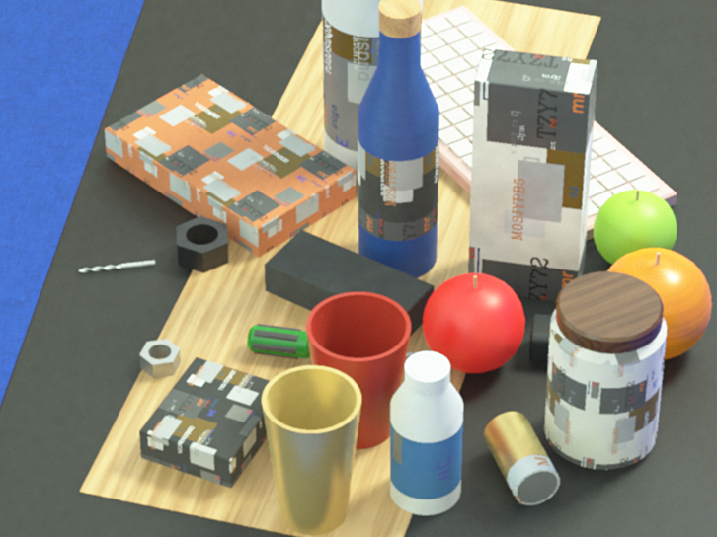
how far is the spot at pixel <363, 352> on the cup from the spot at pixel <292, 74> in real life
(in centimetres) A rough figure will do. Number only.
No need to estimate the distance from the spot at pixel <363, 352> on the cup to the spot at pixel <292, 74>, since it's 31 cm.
31
